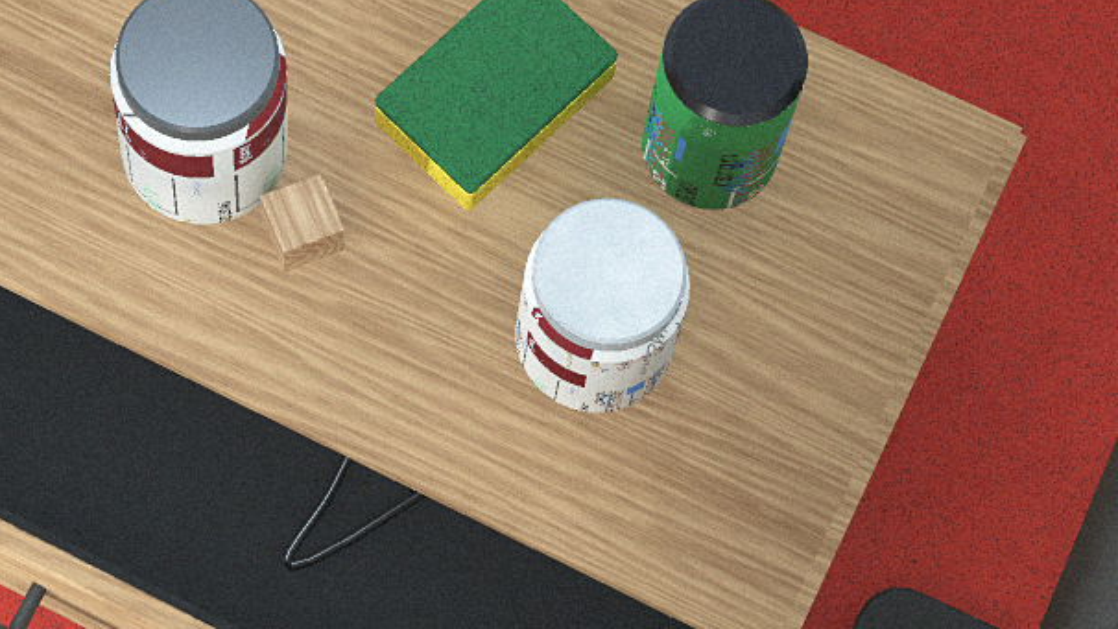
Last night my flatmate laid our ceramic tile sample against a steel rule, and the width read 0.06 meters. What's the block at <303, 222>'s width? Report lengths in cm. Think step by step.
Distance ≈ 172.6 cm
Opposite edges: (270, 234), (334, 210)
Size in the image = sqrt((334 - 270)^2 + (234 - 210)^2) = 68 px
Focal length ≈ 3650 px
Physical size = distance * size in the image / focal length = 172.6 * 68 / 3650 = 3.2 cm
